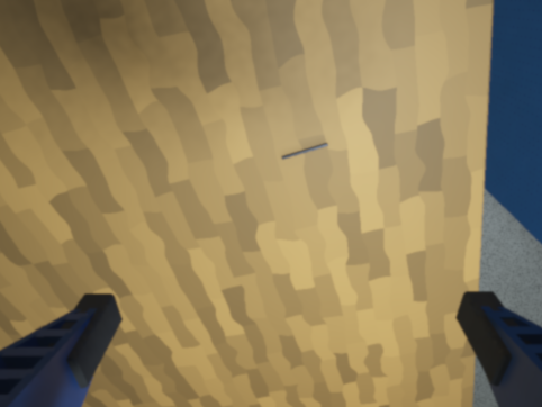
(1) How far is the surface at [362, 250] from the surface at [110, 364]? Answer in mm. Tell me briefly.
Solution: Just about 356 millimetres.
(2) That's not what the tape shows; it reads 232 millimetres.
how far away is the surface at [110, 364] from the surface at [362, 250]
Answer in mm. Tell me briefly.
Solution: Using the given value, 232 millimetres.
